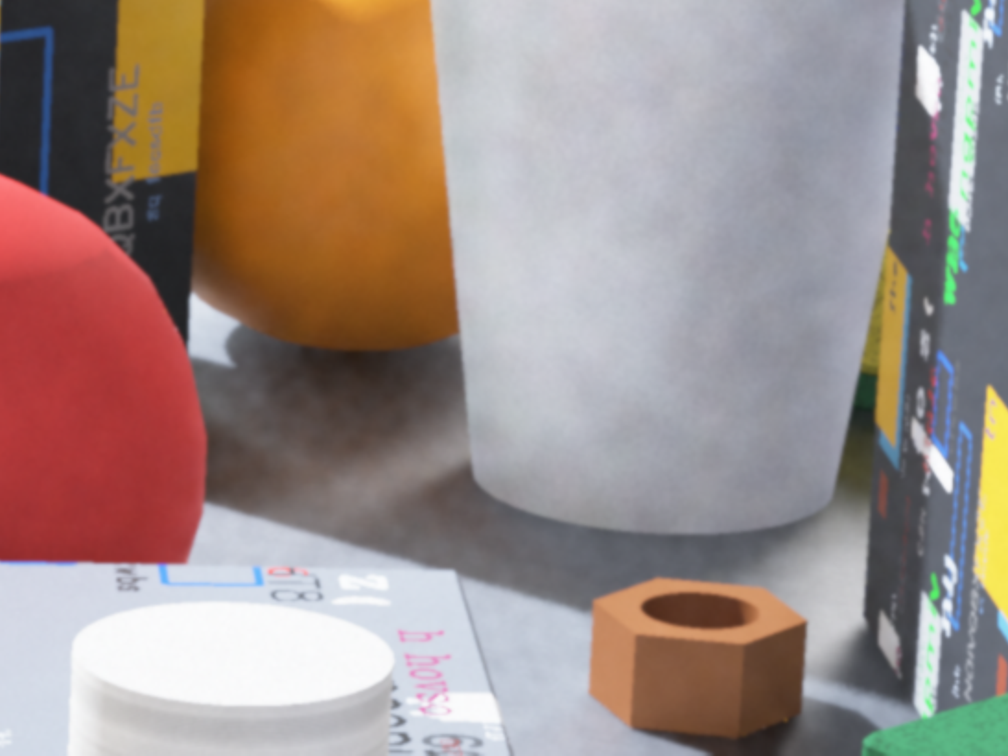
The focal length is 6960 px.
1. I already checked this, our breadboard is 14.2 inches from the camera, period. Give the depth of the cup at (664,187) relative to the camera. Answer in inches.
39.8 inches
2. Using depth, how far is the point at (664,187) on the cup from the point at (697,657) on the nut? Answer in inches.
3.7 inches
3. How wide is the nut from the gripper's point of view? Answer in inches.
1.1 inches
